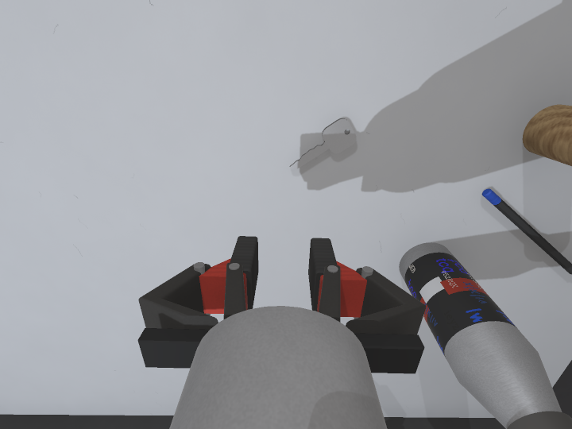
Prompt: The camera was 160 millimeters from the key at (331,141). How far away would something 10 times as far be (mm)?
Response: It works out to 1600 millimeters.

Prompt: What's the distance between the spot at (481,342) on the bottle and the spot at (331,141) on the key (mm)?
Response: It comes to 124 millimeters.

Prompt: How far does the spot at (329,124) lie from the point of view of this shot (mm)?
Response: 158 millimeters.

